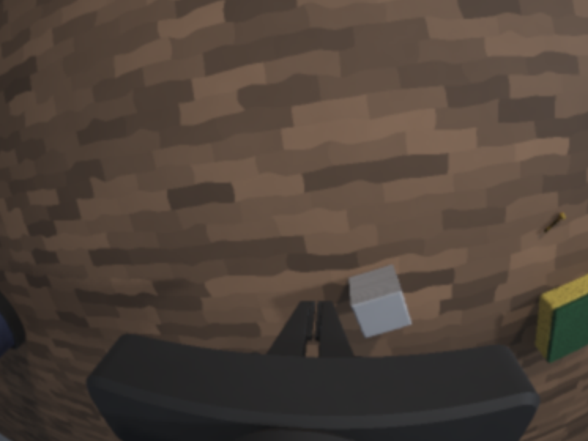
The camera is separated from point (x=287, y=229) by 22.4 centimeters.
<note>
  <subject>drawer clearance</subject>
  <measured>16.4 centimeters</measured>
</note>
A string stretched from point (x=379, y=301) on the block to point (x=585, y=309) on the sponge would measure 18 centimeters.
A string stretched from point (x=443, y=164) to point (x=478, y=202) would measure 3.8 centimeters.
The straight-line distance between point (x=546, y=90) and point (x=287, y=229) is 20 centimeters.
